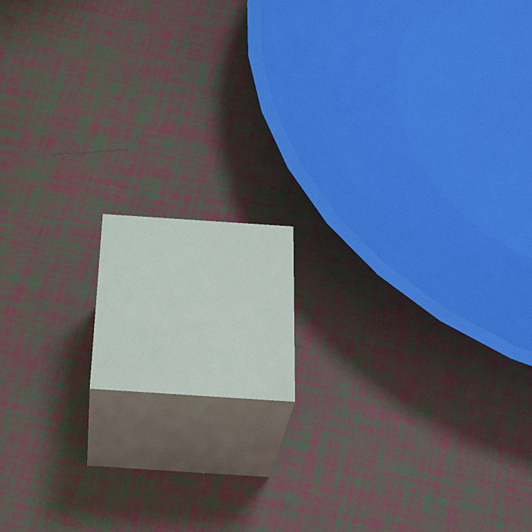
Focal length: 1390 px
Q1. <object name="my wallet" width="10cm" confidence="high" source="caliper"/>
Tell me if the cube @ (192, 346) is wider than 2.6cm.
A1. Yes.

